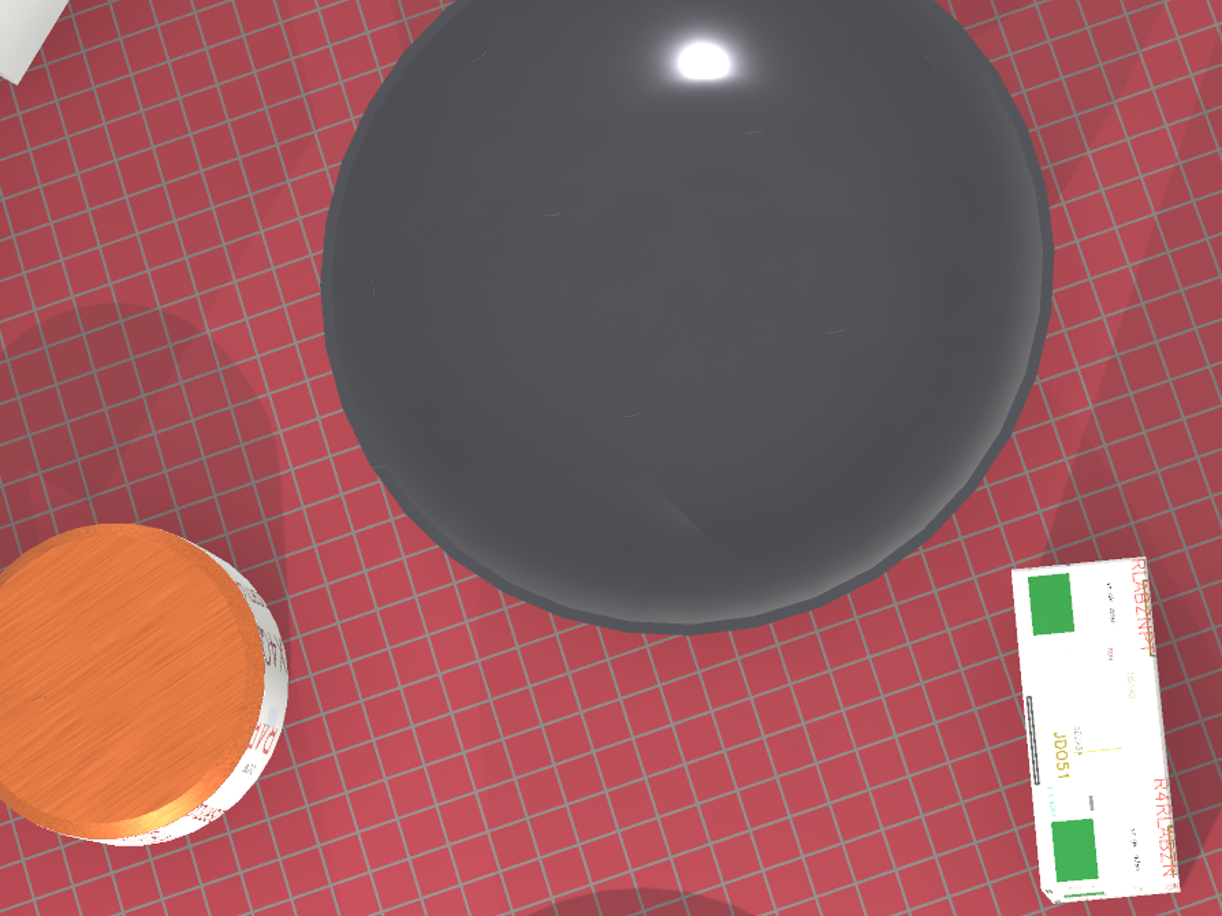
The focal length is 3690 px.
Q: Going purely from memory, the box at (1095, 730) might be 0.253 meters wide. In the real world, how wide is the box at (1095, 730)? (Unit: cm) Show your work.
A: Distance: about 91.9 cm
Opposite edges: (1026, 737), (1162, 724)
Size in pixels = sqrt((1162 - 1026)^2 + (737 - 724)^2) = 137 px
Physical size = distance * size in pixels / focal length = 91.9 * 137 / 3690 = 3.4 cm
